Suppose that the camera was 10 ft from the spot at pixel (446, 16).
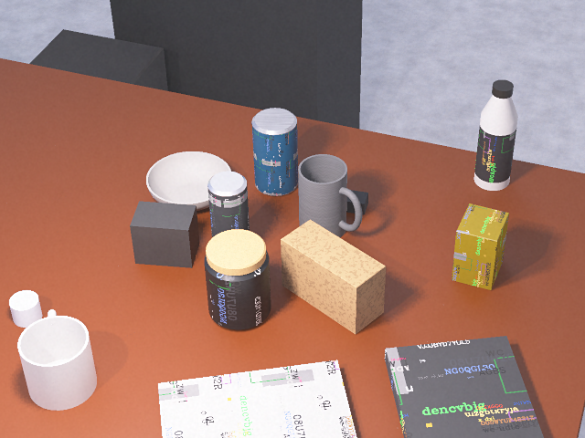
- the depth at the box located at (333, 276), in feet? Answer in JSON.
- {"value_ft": 4}
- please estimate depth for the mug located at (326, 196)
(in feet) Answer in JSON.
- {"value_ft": 4.3}
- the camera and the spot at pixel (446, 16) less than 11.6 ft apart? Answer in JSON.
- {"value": true}
